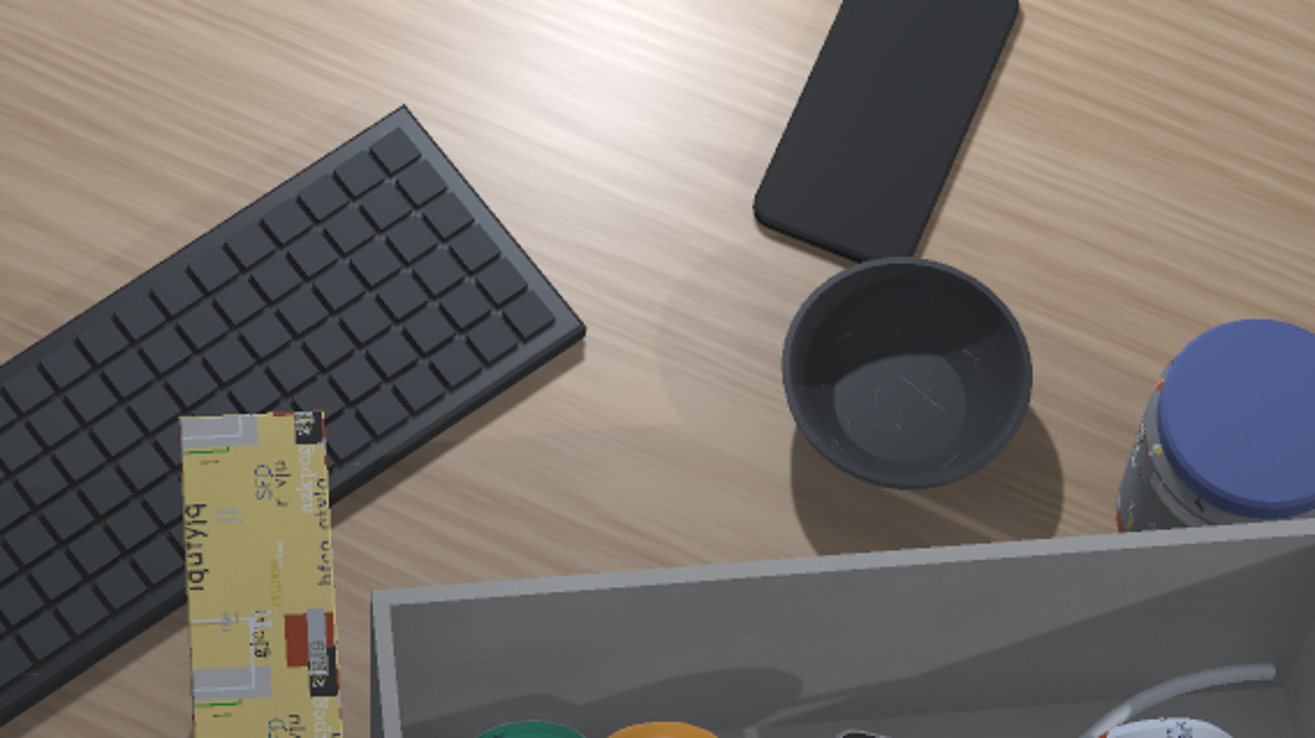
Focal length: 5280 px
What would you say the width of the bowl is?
0.1 m
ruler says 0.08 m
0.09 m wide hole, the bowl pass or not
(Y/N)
Y
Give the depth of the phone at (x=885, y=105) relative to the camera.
1.77 m
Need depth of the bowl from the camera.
1.73 m
